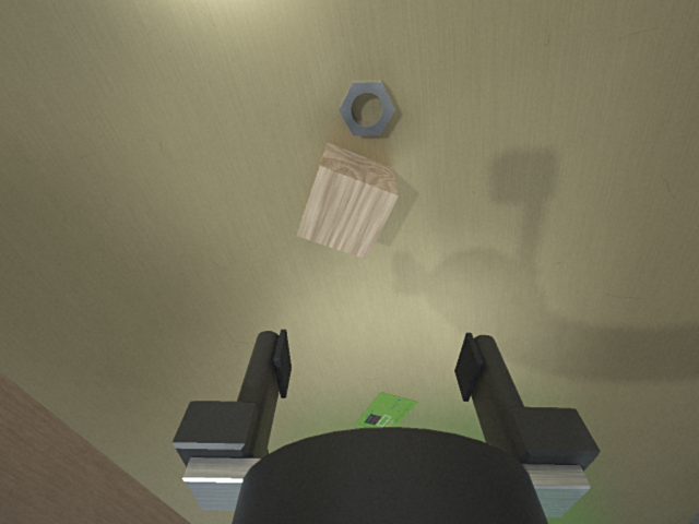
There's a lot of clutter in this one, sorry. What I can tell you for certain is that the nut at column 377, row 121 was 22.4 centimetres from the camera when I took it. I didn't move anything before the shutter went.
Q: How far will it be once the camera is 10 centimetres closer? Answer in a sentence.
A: Going by the figure you gave, it's 12.4 centimetres.
